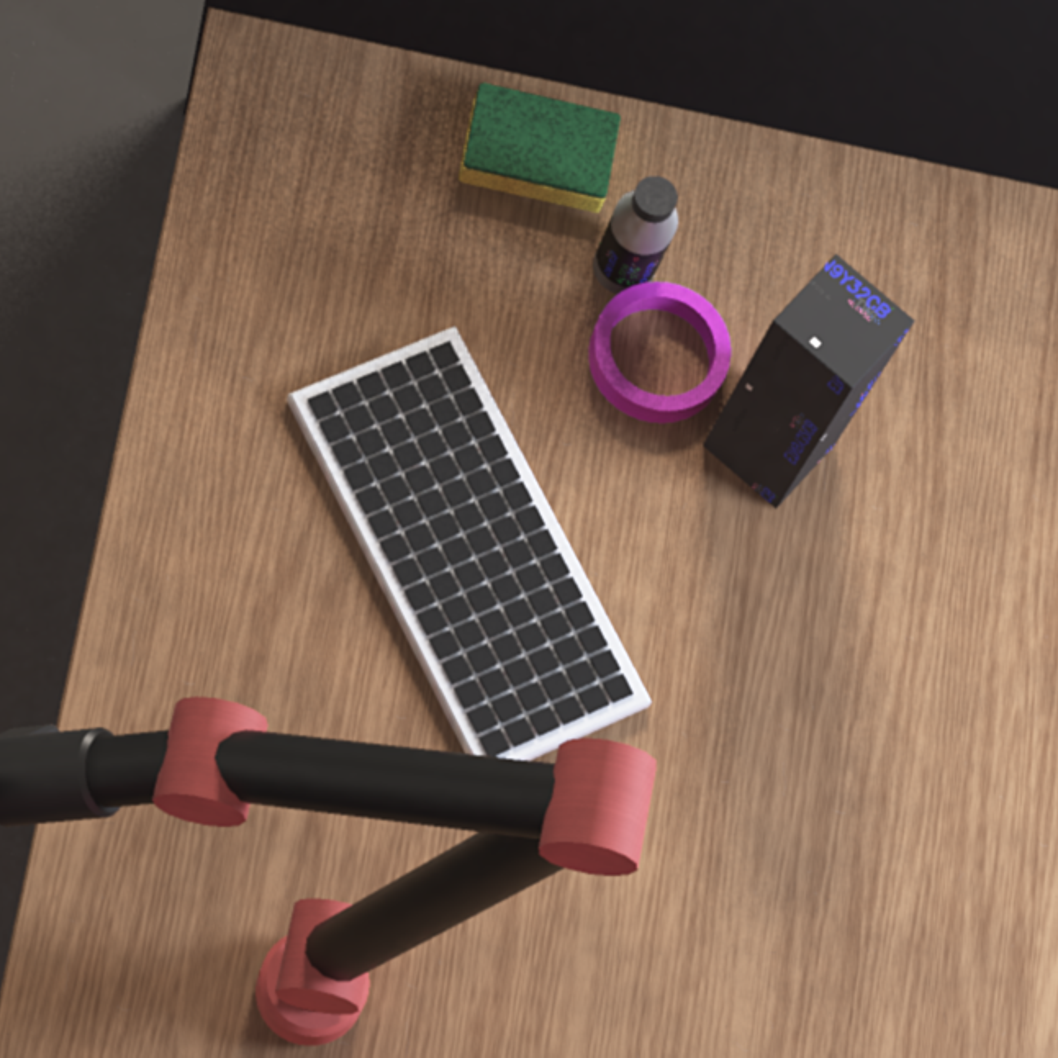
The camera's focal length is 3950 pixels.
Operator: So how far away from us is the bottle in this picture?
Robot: 2.73m
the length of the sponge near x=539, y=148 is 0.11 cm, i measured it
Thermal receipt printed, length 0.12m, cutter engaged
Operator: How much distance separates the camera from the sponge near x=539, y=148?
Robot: 2.81m
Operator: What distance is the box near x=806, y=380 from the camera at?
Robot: 2.6m
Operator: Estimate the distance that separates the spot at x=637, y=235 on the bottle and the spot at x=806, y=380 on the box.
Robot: 0.2m
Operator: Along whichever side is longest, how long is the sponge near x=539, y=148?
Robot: 0.11 cm can't be right. It looks like about 0.11m.
